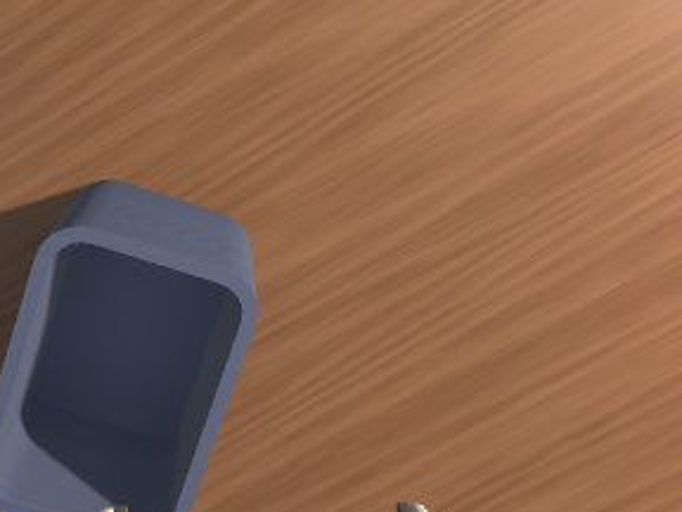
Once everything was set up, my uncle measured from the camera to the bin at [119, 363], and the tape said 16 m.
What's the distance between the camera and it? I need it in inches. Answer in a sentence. 16 m can't be right. It looks like about 15.9 inches.
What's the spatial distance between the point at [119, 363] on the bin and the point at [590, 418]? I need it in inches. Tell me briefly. Looks like 8.6 inches.
